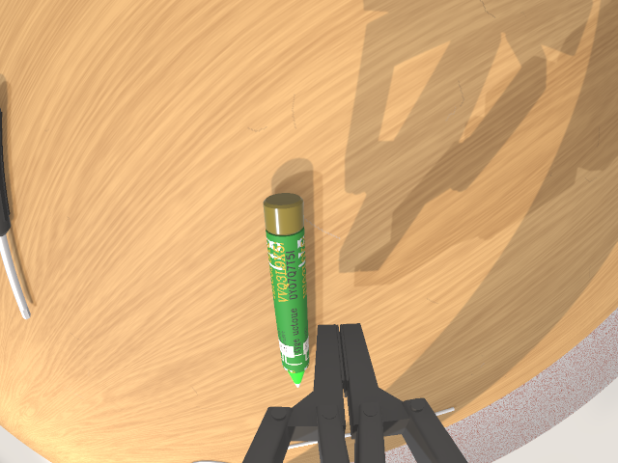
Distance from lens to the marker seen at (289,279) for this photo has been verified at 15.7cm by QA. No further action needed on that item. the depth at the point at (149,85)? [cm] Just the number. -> 12.6
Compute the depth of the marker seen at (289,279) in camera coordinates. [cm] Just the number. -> 15.7
